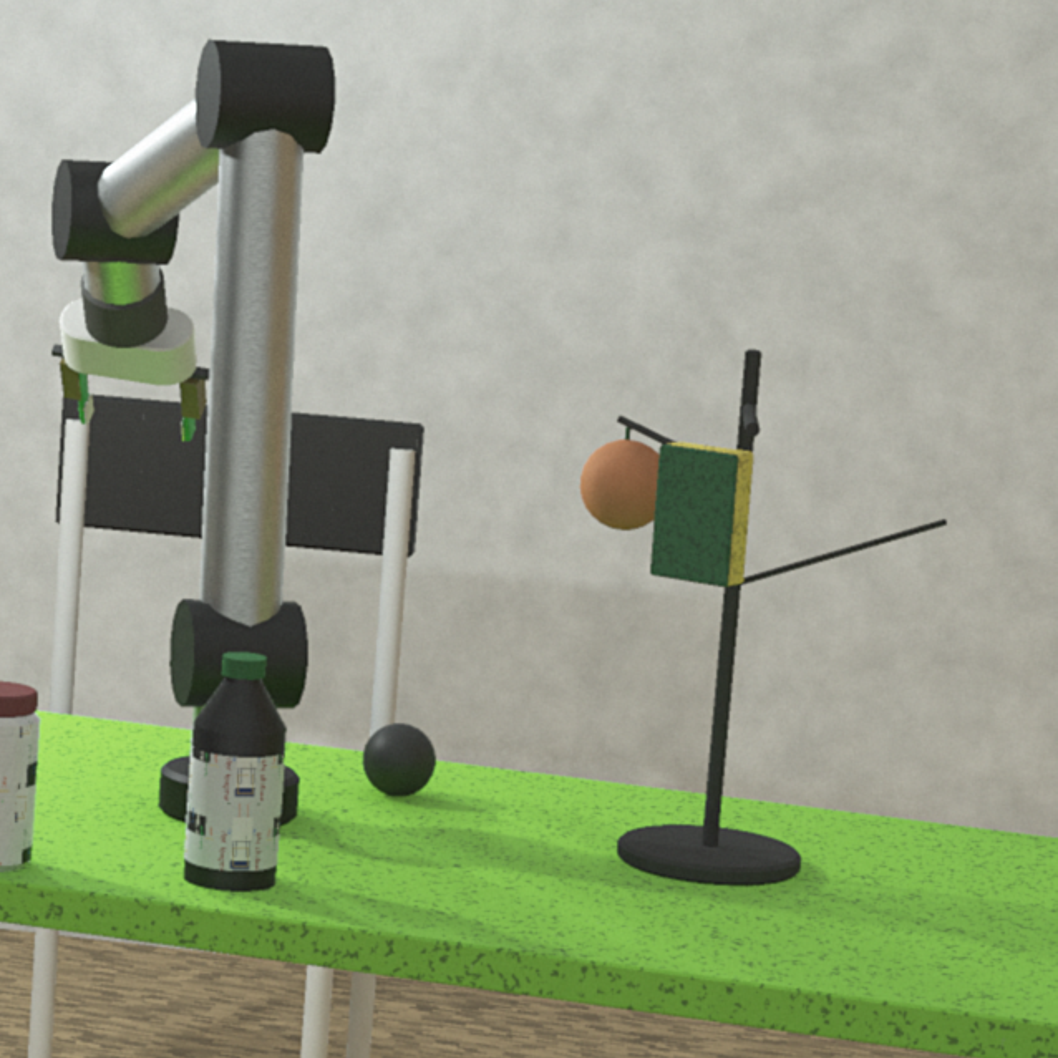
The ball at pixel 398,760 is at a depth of 3.04m.
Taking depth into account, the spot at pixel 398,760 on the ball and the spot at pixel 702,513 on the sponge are 0.42m apart.
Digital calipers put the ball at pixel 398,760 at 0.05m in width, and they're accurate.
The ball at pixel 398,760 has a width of 0.05m.
